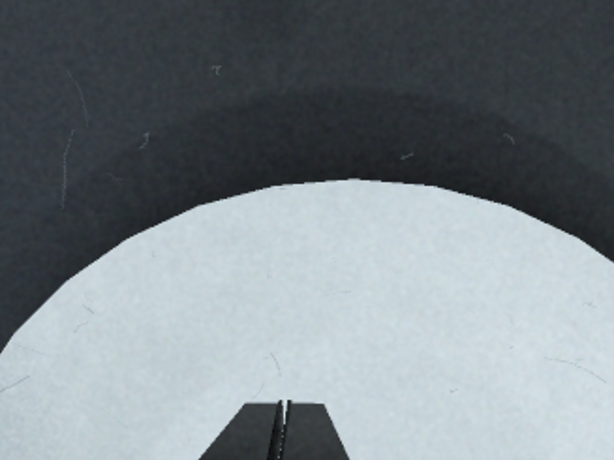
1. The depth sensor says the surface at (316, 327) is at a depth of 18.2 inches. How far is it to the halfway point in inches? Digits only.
9.1
